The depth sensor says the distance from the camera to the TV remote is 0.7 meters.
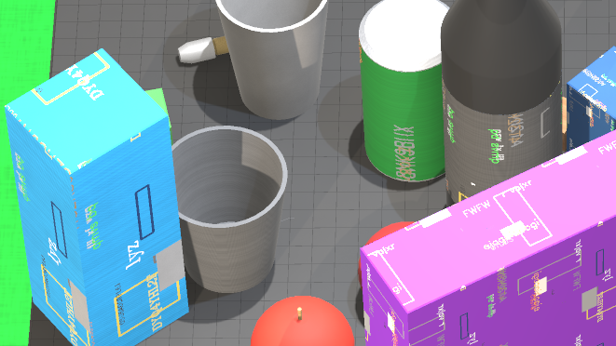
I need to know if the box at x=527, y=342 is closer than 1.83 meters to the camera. no
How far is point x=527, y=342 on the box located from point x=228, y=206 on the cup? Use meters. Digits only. 0.38
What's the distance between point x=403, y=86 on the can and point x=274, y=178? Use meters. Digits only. 0.1
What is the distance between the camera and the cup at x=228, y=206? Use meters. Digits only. 3.21
